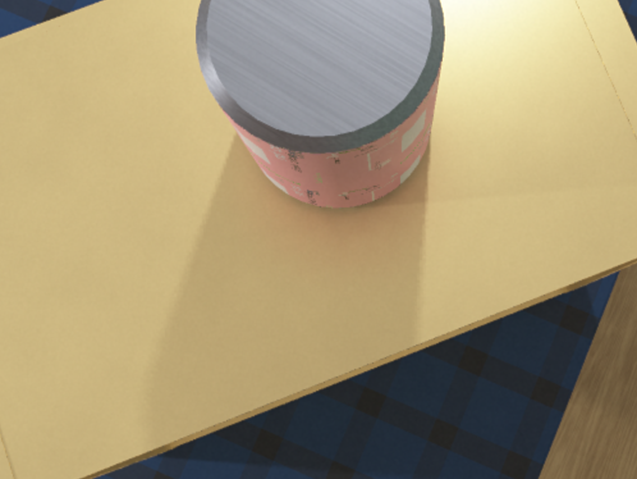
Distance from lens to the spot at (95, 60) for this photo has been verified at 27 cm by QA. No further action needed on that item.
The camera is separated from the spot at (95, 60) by 27 cm.
